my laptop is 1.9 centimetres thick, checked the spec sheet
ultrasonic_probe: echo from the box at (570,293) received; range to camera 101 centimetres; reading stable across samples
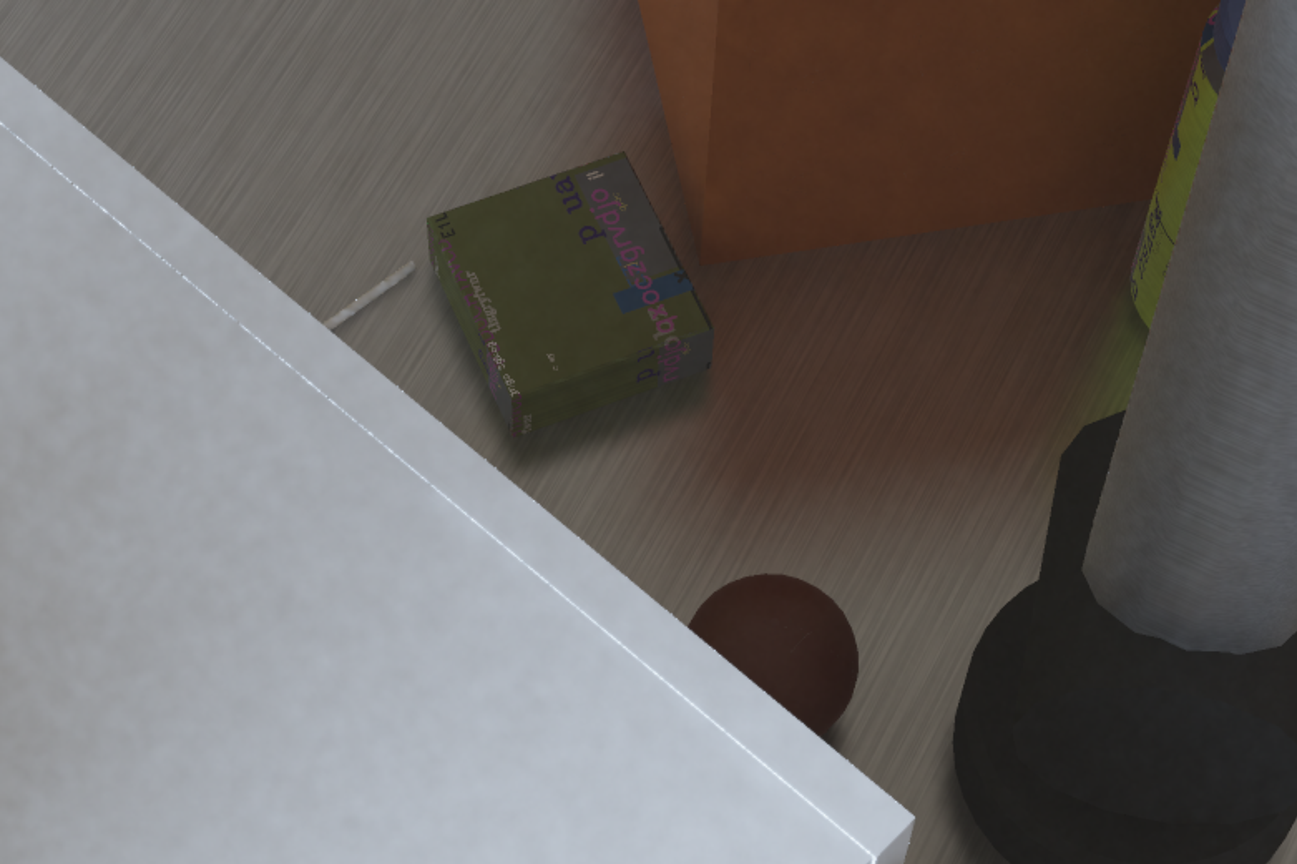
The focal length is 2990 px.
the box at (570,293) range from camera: 101 centimetres
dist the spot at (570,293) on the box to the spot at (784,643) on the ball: 16.4 centimetres
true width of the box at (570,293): 7.8 centimetres
